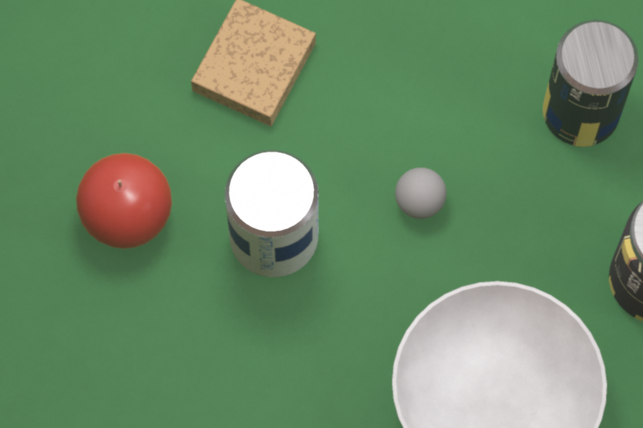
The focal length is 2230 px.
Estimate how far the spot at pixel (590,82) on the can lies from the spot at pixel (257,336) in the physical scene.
0.34 meters

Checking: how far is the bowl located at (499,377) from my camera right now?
1.82 meters

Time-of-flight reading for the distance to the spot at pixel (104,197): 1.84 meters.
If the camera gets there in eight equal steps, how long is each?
0.23 meters

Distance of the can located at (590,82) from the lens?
1.82 meters

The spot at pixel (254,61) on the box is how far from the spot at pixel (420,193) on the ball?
0.19 meters

